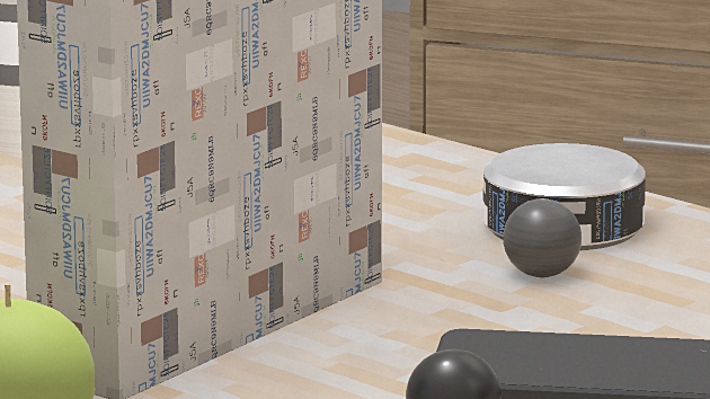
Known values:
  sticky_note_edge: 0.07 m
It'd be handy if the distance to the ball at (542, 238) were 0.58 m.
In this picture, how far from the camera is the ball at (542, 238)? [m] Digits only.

1.77

